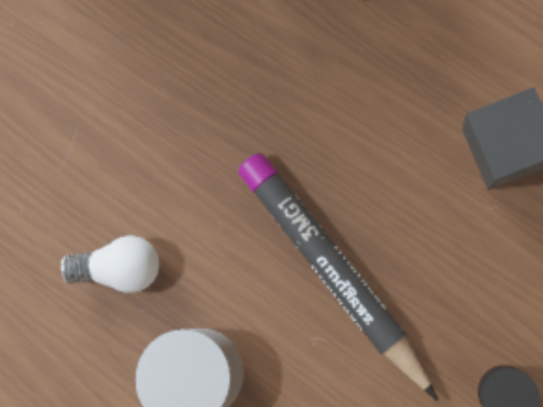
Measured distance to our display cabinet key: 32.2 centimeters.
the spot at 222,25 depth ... 33.7 centimeters.
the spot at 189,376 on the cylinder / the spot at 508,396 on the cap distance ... 11.5 centimeters.
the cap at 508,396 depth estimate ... 28.3 centimeters.
